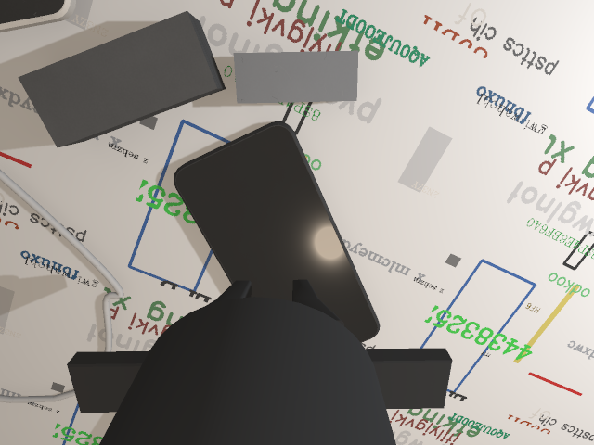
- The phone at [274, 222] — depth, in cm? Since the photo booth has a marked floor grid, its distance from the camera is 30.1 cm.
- The stated value is 30.1 cm.
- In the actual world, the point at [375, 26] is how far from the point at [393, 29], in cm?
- It comes to 1.3 cm.
